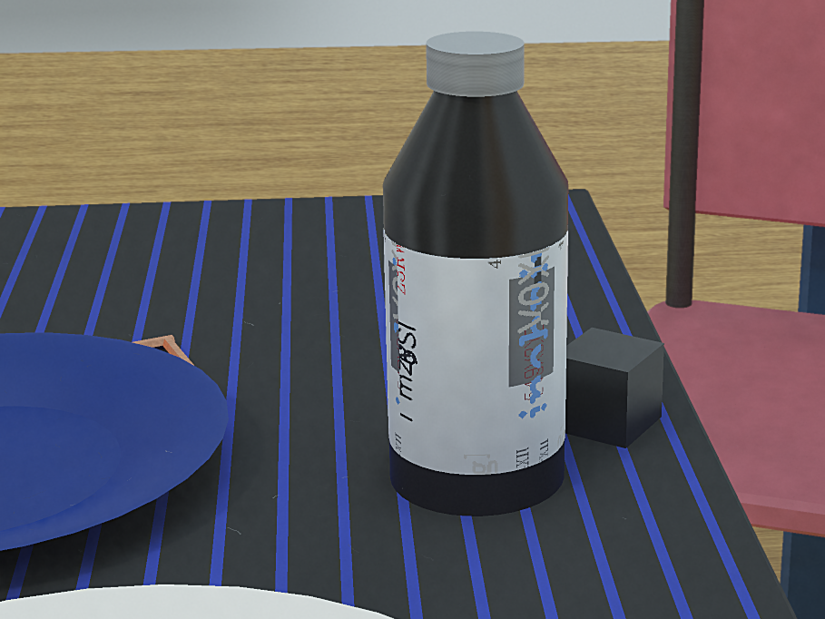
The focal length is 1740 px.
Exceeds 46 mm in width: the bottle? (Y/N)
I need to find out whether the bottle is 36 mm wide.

Y

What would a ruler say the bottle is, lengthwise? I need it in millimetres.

154 mm

